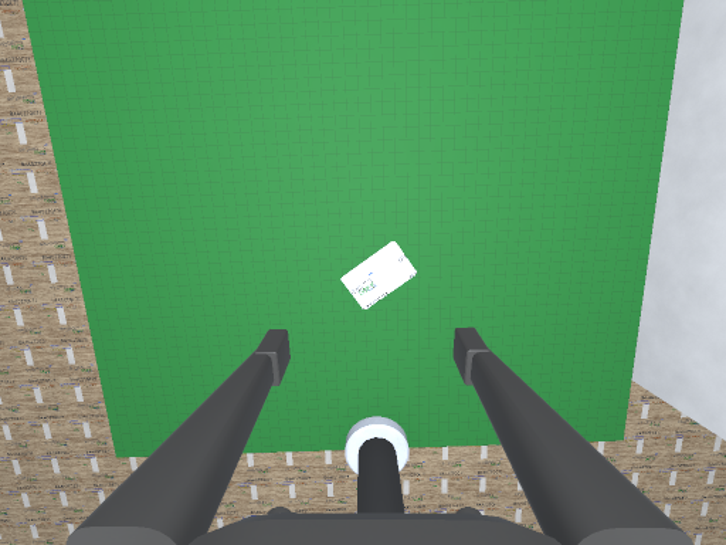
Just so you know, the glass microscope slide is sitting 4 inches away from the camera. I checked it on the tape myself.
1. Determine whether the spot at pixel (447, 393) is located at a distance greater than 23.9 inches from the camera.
No
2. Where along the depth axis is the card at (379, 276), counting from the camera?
17.2 inches
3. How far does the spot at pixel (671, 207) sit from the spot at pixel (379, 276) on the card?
21.1 inches
